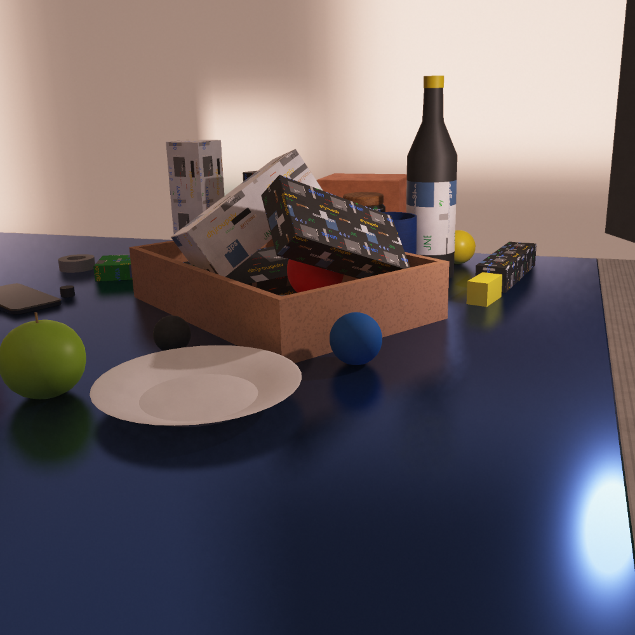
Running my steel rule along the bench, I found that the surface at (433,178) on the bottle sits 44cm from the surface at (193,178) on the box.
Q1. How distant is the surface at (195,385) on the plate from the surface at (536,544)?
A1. 34.1cm

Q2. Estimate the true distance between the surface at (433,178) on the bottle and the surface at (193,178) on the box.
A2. According to the information above, 44cm.

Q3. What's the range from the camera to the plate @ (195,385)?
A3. 65.6cm.

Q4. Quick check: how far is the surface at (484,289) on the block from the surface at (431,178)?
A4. I get 18.4cm.

